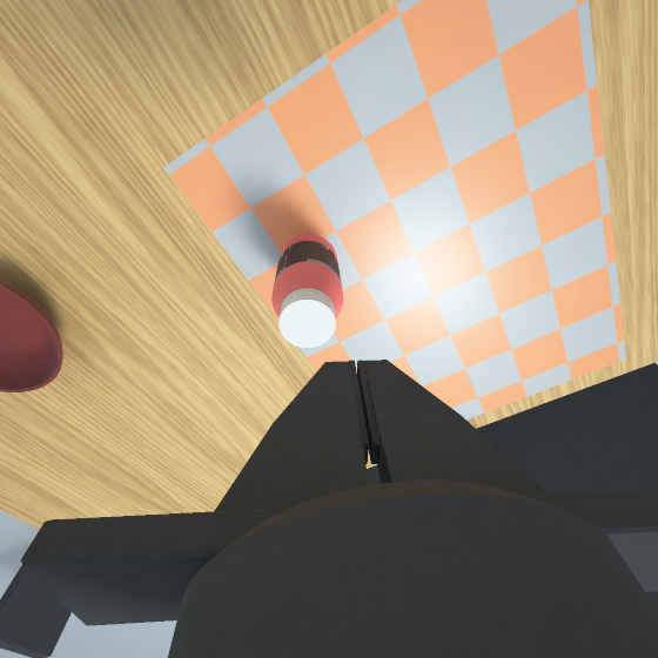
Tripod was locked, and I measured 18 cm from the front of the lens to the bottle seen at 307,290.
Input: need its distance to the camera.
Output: 18 cm
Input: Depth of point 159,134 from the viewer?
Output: approximately 20.5 cm
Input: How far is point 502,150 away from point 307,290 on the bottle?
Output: approximately 15.4 cm
